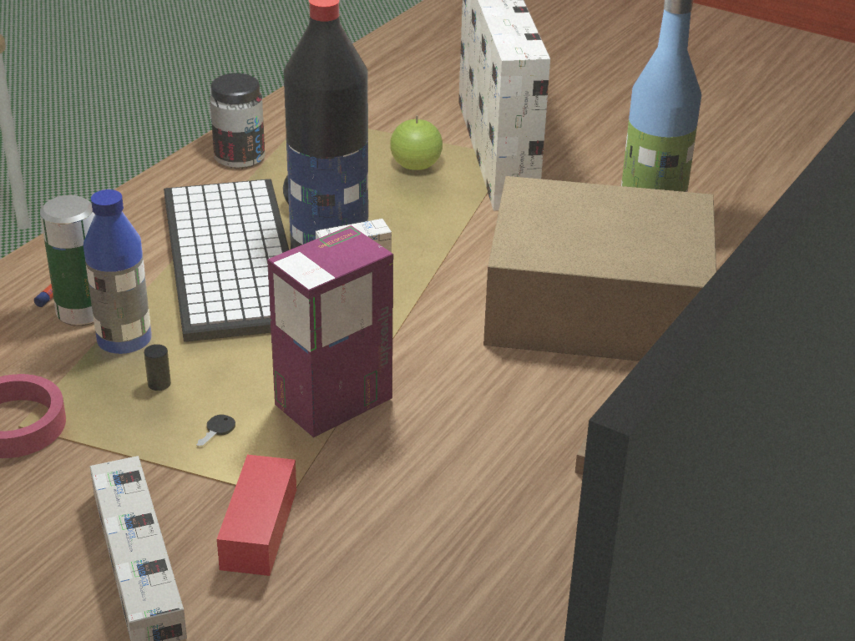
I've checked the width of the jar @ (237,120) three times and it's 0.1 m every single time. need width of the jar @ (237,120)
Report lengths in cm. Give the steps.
Real size = 10.0 cm (your figure)
So the width is 10.0 cm.
